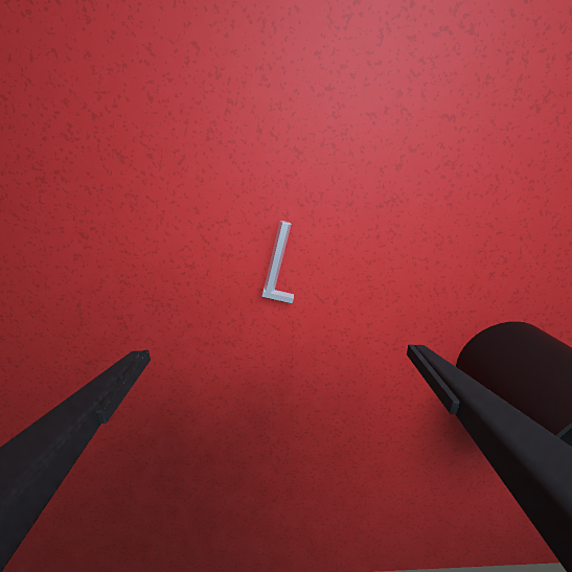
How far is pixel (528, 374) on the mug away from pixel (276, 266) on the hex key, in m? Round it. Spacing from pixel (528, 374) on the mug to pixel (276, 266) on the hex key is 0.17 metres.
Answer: Taking depth into account, pixel (528, 374) on the mug and pixel (276, 266) on the hex key are 0.17 metres apart.
